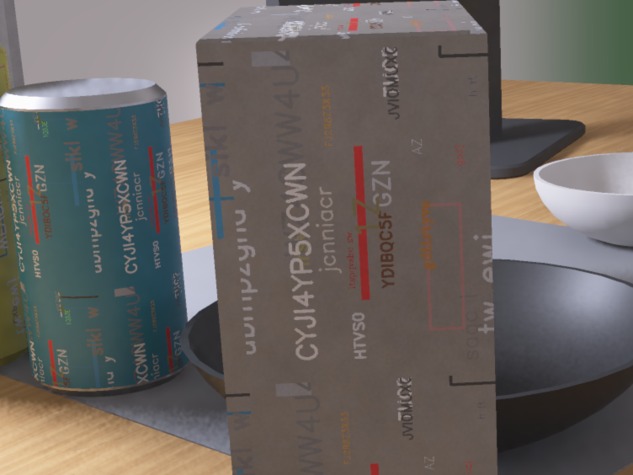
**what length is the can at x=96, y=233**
About 0.128 m

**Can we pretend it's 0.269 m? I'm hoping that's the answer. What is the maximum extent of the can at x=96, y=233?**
About 0.128 m

